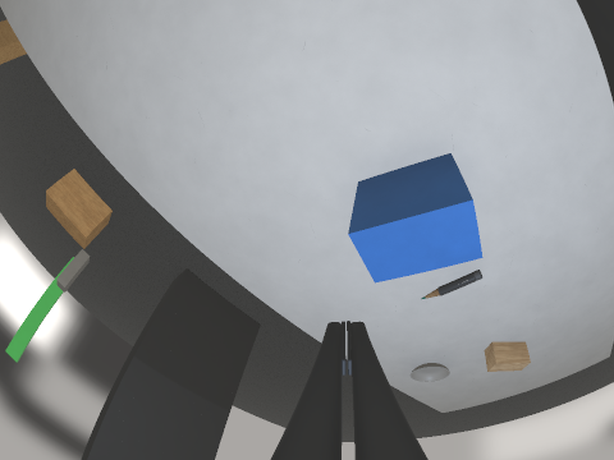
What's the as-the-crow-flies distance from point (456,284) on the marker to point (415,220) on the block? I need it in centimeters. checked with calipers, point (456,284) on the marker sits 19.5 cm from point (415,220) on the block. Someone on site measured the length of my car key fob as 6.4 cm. In the real scene, point (456,284) on the marker and point (415,220) on the block are separated by 19.5 cm, point to point.
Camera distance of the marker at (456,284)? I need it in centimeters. The z-distance from the camera to the marker at (456,284) is 33.6 cm.
